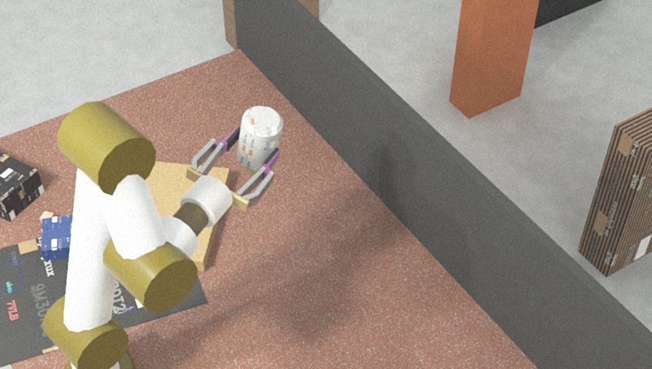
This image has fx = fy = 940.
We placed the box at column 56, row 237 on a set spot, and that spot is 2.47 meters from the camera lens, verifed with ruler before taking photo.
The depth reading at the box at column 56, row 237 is 2.47 meters.
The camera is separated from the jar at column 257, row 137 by 2.05 meters.
